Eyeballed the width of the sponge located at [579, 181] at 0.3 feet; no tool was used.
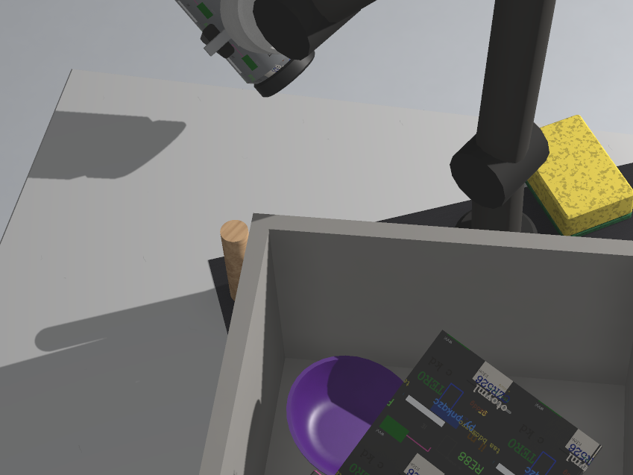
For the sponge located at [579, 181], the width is 0.2 feet.
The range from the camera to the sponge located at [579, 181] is 4.5 feet.
